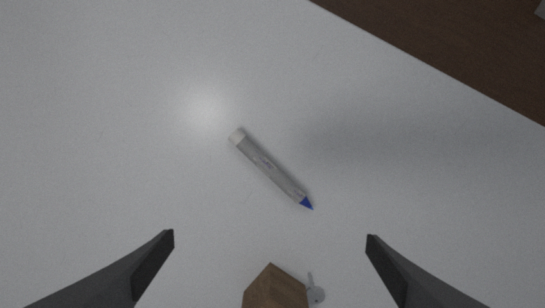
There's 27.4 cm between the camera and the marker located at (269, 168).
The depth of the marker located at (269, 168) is 27.4 cm.
